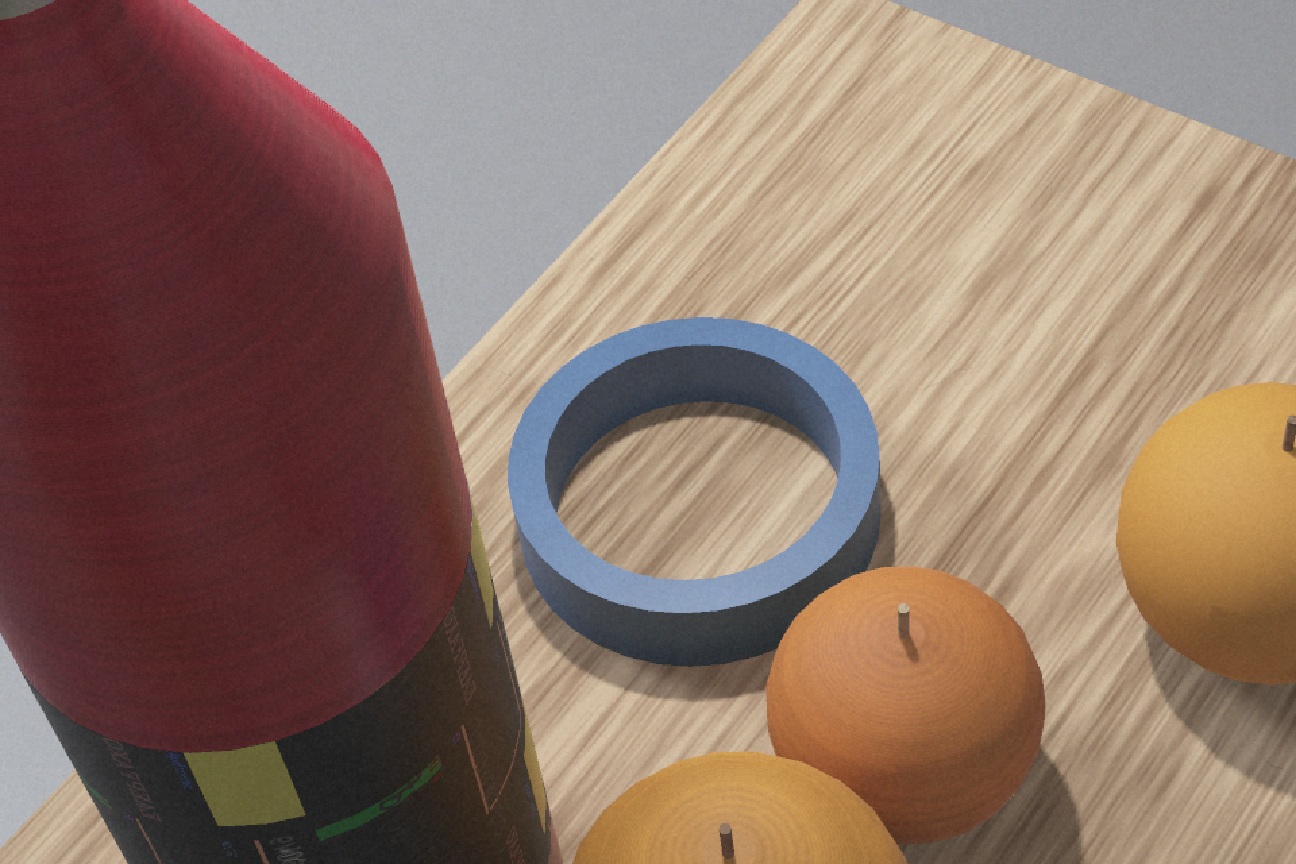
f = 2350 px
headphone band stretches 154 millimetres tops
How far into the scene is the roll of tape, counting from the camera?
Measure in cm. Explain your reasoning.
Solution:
Actual size ≈ 9.3 cm
Endpoints: (519, 531), (877, 451)
Apparent size = √((877 - 519)² + (531 - 451)²) = 367 px
Depth = focal length × actual size / apparent size = 2350 × 9.3 / 367 = 59.6 cm
